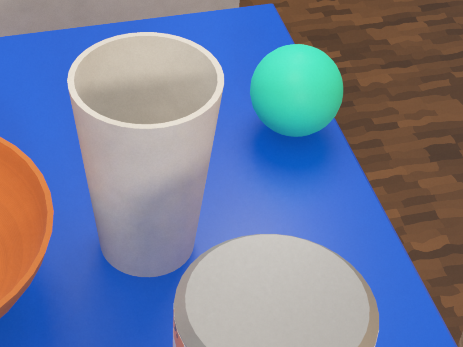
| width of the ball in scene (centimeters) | 5.3 |
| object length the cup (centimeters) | 12.3 |
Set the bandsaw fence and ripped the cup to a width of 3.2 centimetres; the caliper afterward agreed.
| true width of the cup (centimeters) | 3.2 |
